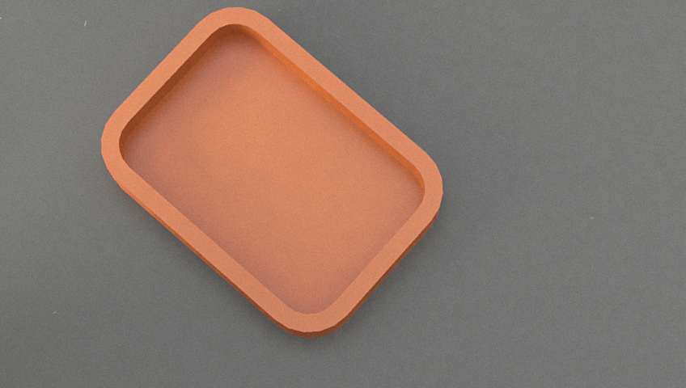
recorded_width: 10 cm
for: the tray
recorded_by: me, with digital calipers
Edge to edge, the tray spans 10 cm.
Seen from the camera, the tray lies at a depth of 53 cm.
